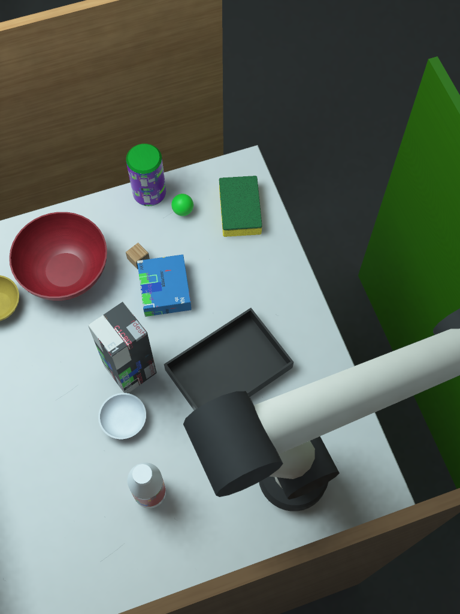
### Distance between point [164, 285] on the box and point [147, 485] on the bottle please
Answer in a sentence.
It's about 38.9 cm.

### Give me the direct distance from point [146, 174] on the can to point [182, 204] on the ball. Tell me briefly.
roughly 9.8 cm

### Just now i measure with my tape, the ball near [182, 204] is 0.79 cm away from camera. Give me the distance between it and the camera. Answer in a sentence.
That 0.79 cm doesn't fit this picture. I'd estimate 156.7 cm.

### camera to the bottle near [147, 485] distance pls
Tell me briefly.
127.3 cm, roughly.

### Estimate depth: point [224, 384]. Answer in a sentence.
It's 145.9 cm away.

